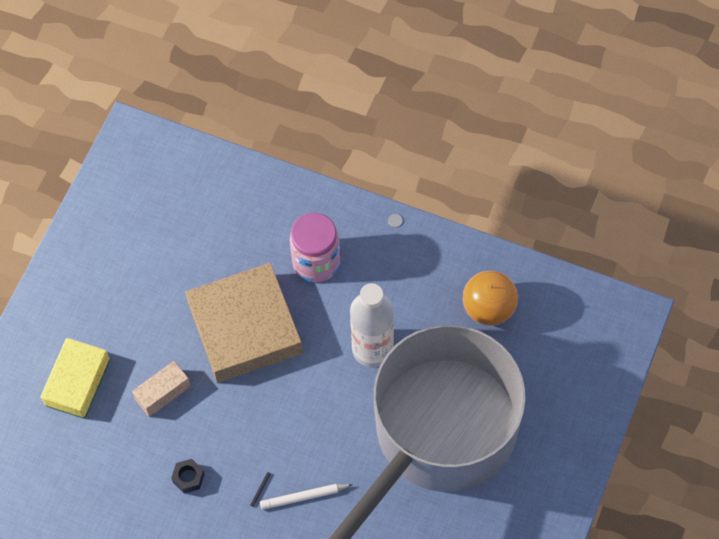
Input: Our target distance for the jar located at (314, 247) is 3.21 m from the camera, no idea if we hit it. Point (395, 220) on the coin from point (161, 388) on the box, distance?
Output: Just about 0.42 m.
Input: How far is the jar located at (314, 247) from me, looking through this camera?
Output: Around 2.52 m.
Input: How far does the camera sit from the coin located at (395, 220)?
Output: That's 2.64 m.
